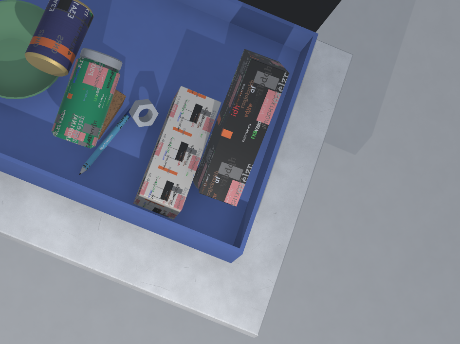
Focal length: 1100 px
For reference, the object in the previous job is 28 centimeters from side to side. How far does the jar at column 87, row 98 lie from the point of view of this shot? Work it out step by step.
Actual size ≈ 7.0 cm
Endpoints: (66, 90), (109, 105)
Size in the image = √((109 − 66)² + (105 − 90)²) = 46 px
Depth = focal length × actual size ÷ size in the image = 1100 × 7.0 ÷ 46 = 167.4 cm
